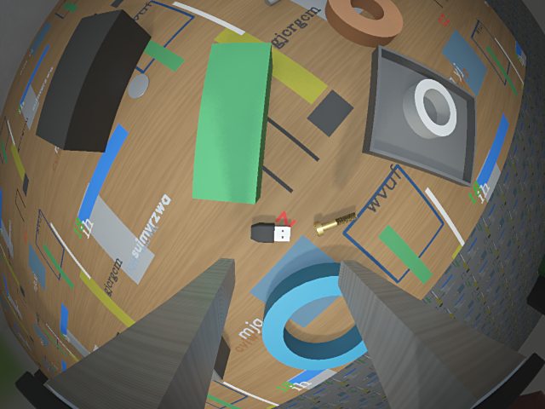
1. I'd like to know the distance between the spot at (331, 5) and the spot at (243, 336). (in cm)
31.3 cm
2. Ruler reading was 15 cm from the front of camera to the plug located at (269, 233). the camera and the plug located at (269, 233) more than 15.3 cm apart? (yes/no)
no
